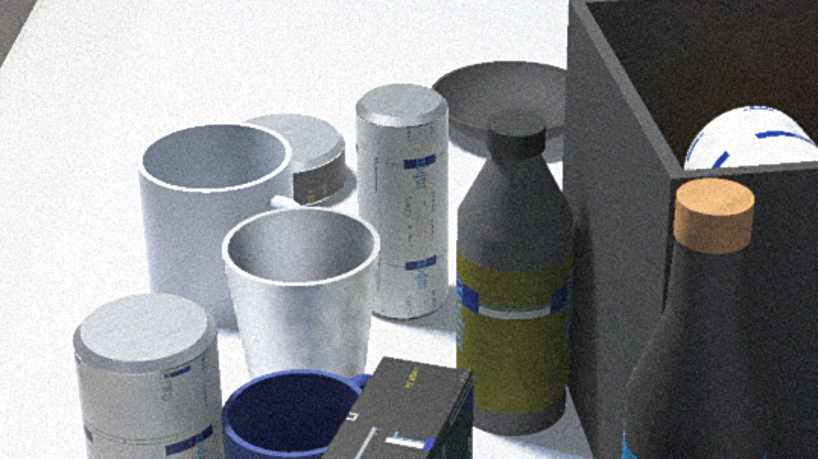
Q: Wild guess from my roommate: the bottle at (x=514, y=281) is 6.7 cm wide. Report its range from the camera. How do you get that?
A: Physical size ≈ 5.9 cm
Edge pixels: (456, 272), (570, 272)
Size in the image = 570 - 456 = 114 px
Focal length ≈ 1720 px
Depth = focal length * physical size / size in the image = 1720 * 5.9 / 114 = 89.0 cm
